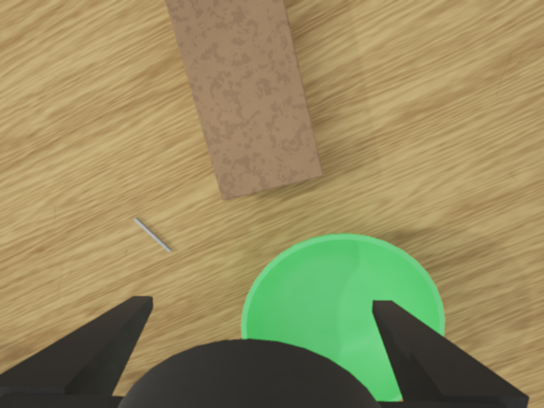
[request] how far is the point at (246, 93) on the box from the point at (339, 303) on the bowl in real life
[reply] About 0.146m
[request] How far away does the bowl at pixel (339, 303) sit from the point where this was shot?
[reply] About 0.241m
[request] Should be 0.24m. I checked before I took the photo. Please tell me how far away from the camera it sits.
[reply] 0.24m
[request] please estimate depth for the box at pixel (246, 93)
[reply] About 0.197m
